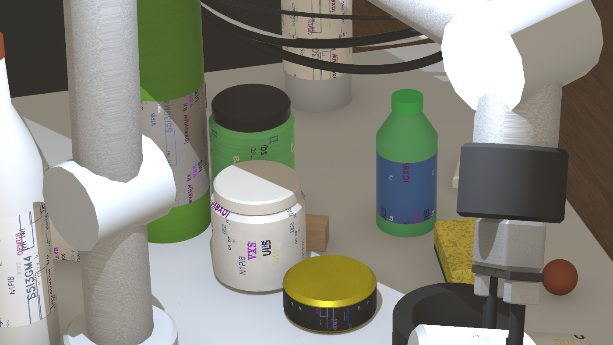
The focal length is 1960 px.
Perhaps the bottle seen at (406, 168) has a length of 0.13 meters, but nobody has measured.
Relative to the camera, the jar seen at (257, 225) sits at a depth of 1.77 meters.
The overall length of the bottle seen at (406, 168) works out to 0.15 meters.
